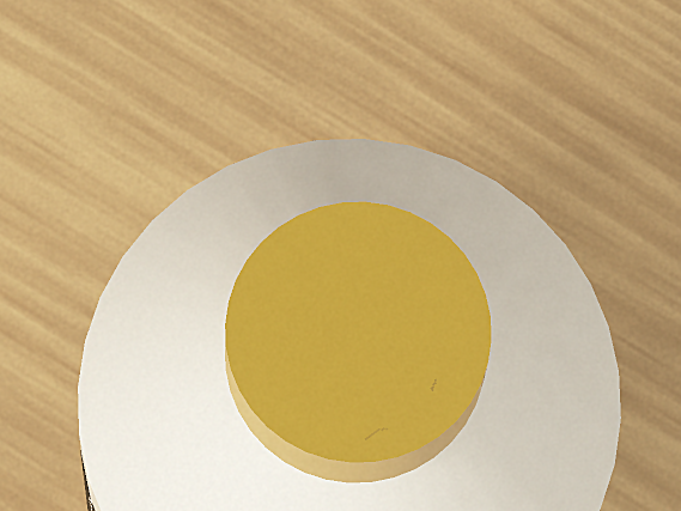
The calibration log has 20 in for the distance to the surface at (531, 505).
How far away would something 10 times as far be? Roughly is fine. 200 in
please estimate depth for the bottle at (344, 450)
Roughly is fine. 19 in
